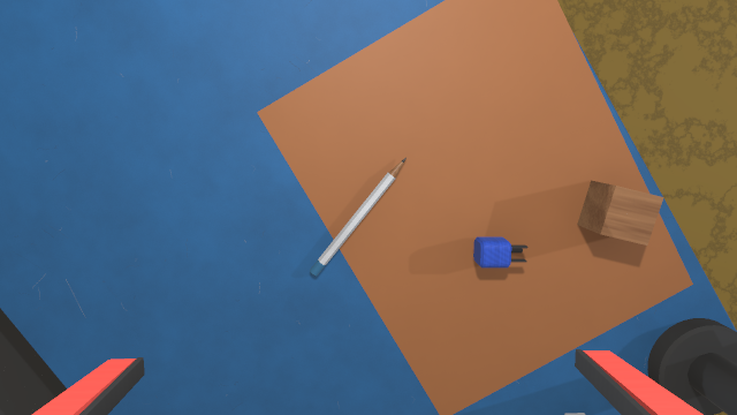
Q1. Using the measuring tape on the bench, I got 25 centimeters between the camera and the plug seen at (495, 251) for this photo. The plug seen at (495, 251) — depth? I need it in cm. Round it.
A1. 25 centimeters

